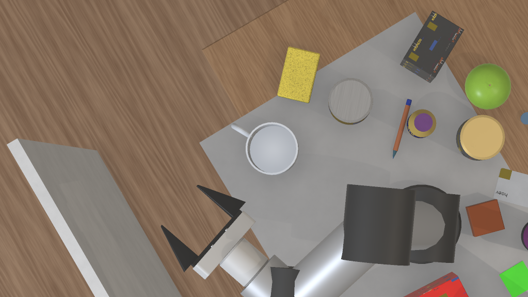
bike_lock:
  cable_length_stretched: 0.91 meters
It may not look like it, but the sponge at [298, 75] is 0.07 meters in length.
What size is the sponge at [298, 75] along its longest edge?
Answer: The overall length of the sponge at [298, 75] works out to 0.07 meters.
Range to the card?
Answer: The card has a depth from the camera of 2.73 meters.
